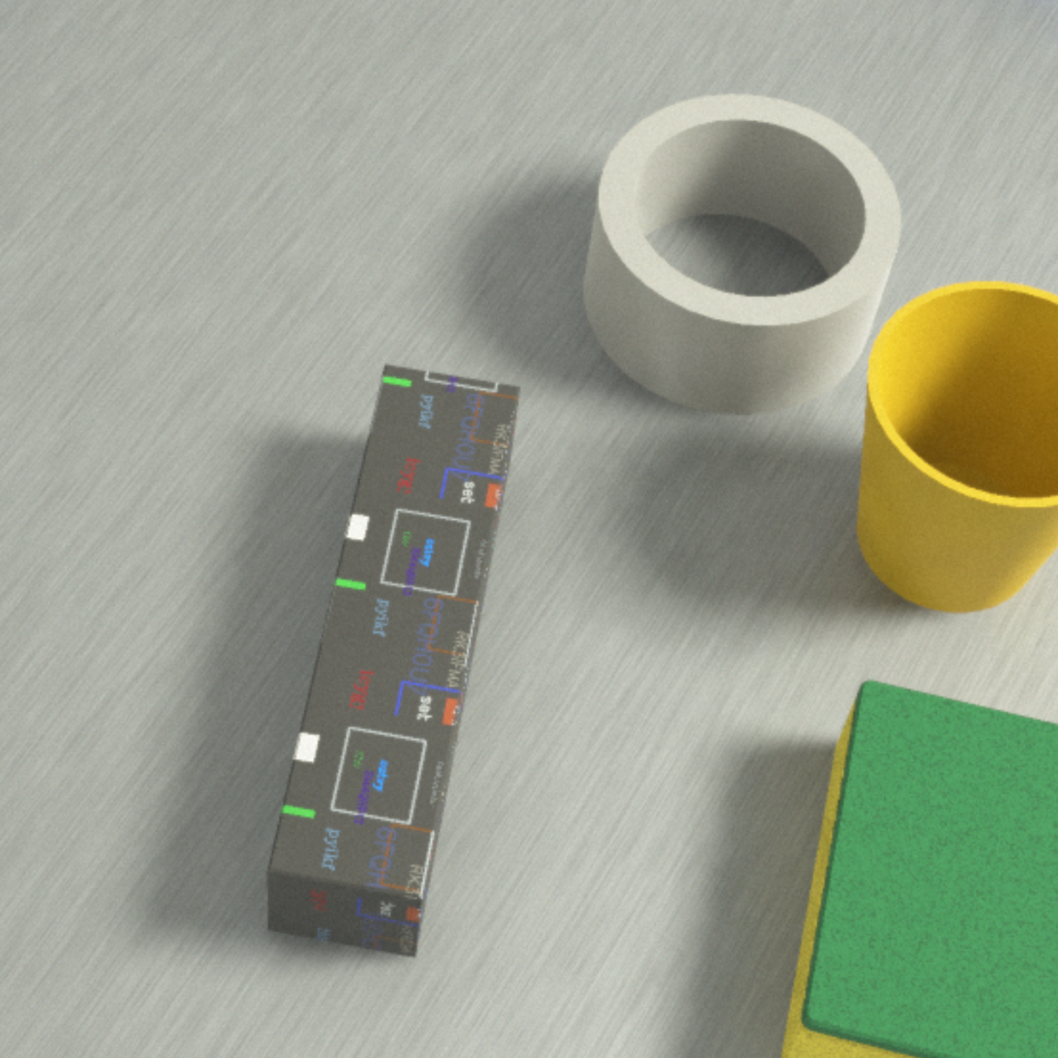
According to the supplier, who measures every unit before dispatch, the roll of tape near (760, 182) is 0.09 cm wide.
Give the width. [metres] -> That 0.09 cm doesn't fit this picture. I'd estimate 0.09 meters.
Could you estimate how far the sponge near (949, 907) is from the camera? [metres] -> Approximately 0.66 meters.
